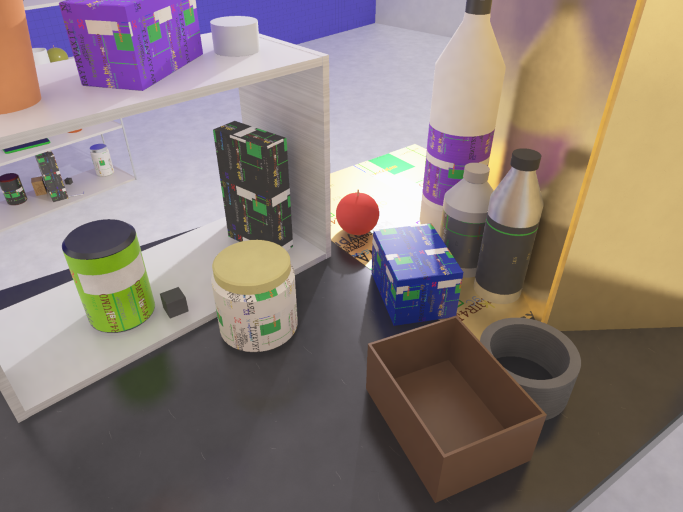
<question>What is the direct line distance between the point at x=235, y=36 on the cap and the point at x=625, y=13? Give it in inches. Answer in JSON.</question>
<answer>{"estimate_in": 14.5}</answer>
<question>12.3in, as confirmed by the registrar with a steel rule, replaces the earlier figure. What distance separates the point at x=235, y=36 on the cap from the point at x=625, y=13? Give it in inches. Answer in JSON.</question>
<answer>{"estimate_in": 12.3}</answer>
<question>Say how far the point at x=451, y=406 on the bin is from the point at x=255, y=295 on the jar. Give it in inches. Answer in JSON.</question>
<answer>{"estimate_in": 7.5}</answer>
